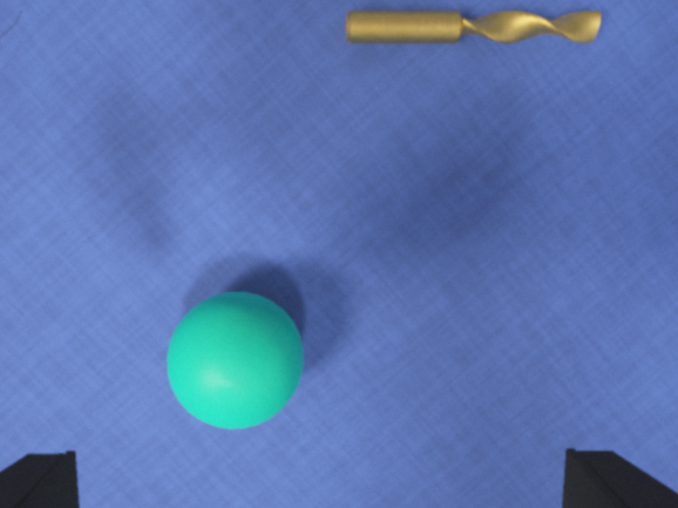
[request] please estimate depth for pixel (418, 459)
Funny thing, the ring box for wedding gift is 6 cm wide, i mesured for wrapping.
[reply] roughly 20.3 cm
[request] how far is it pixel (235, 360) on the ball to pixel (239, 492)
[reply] roughly 7.2 cm
